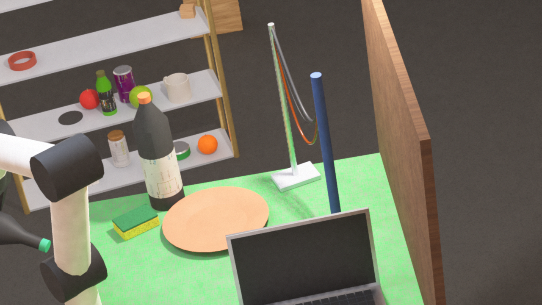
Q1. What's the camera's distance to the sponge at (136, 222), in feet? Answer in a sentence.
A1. I'd say 10.6 ft.

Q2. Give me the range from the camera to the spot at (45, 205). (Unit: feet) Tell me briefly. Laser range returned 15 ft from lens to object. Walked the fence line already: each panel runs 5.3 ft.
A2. Using the given value, 15 ft.

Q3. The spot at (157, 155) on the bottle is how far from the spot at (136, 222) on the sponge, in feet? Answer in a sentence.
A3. It comes to 0.5 ft.

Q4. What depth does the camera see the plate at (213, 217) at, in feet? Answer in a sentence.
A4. That's 10.4 ft.

